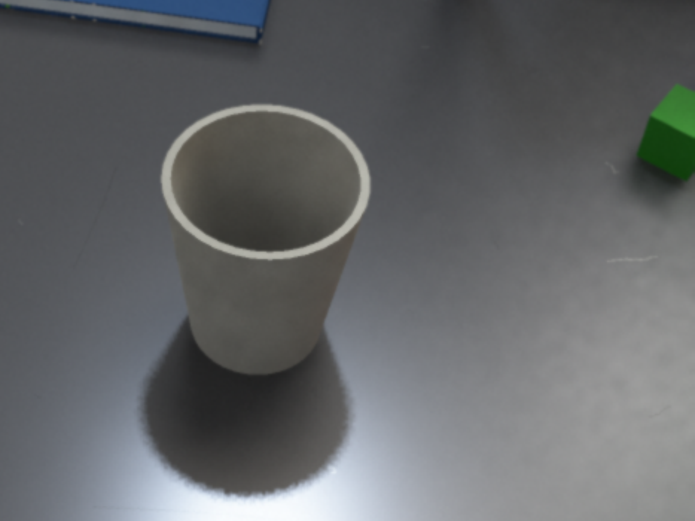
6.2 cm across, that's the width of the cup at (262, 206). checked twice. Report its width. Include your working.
Real span ≈ 6.2 cm, as given
So the width is 6.2 cm.
